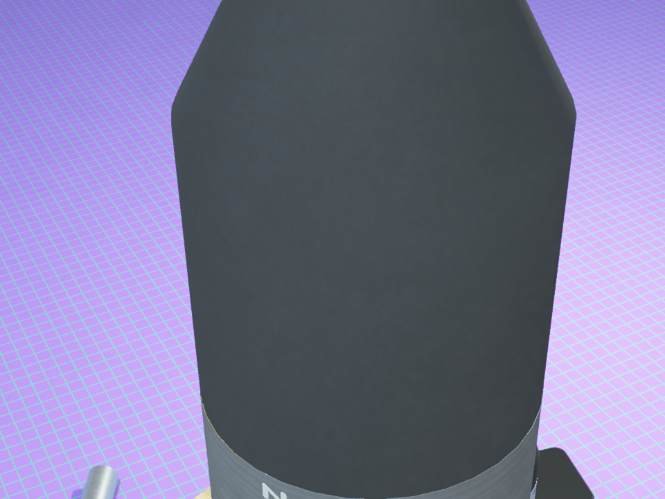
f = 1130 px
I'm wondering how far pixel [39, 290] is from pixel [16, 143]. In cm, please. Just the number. 35.1
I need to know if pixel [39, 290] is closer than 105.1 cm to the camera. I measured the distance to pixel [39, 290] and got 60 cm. Yes.
